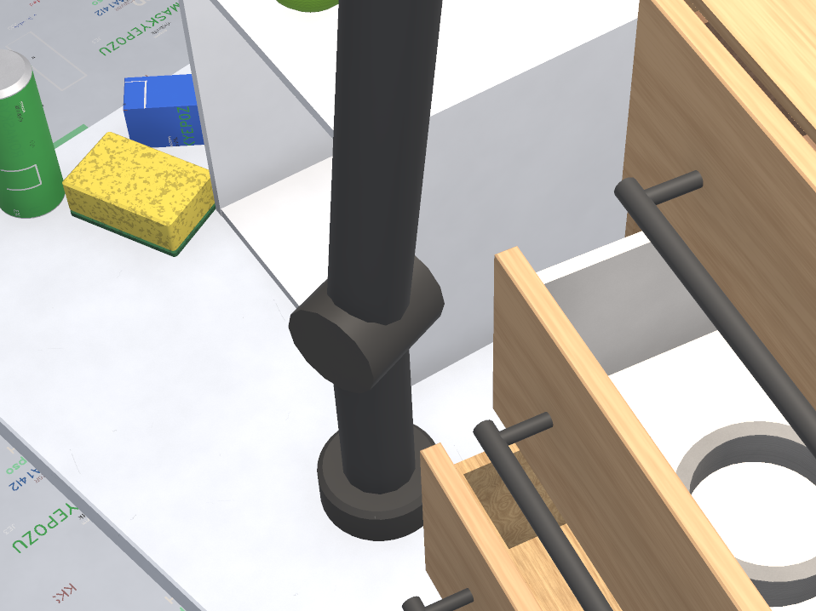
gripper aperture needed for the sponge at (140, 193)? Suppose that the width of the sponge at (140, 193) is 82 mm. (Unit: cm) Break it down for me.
Actual span ≈ 8.2 cm (your figure)
Answer: 8.2 cm
